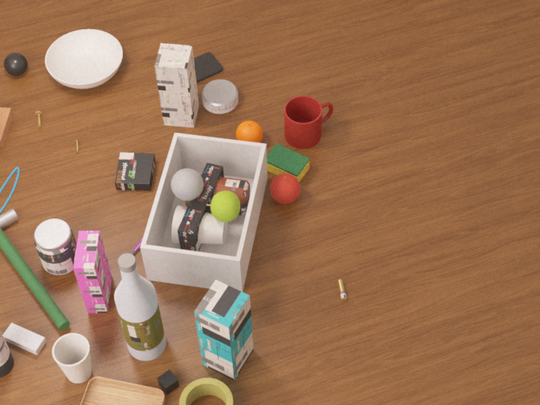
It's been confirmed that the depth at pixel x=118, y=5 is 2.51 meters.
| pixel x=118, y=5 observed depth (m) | 2.51 |
